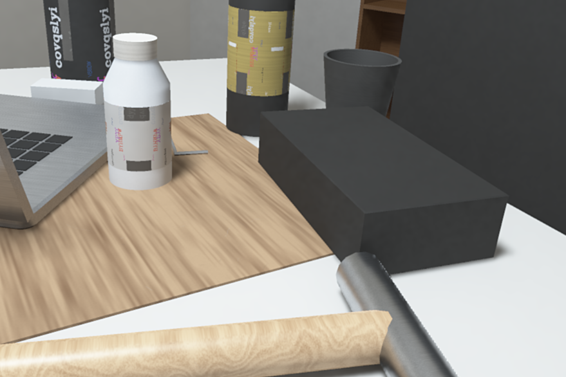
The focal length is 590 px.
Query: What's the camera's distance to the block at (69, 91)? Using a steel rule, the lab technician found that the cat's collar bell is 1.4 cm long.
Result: 59.4 cm
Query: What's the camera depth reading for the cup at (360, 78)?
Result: 51.4 cm
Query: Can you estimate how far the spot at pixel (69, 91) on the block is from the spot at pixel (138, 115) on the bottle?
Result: 21.8 cm
